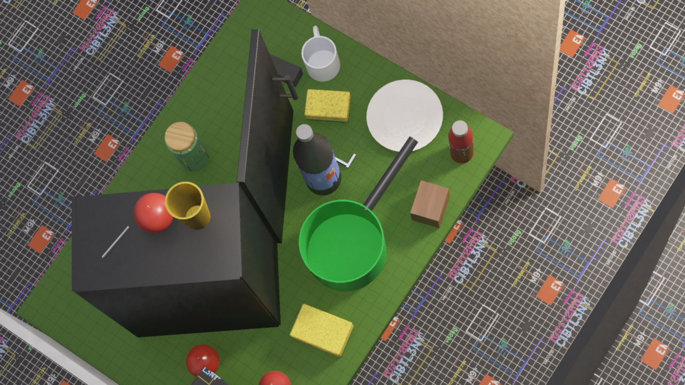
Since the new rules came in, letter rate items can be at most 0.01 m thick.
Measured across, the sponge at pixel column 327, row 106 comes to 0.09 m.
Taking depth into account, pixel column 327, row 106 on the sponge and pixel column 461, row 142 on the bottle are 0.32 m apart.
